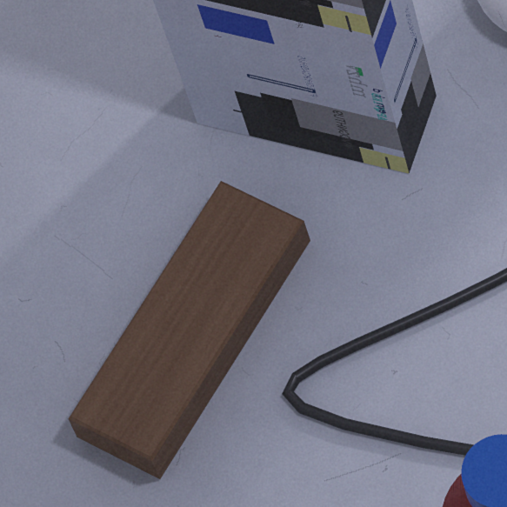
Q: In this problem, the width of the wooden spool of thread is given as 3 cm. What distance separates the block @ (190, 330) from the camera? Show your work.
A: Actual span ~ 4.5 cm
Opposite edges: (144, 300), (236, 357)
Span in pixels = sqrt((236 - 144)**2 + (357 - 300)**2) = 108 px
Focal length ~ 4550 px
Depth = focal length * actual span / span in pixels = 4550 * 4.5 / 108 = 189.6 cm
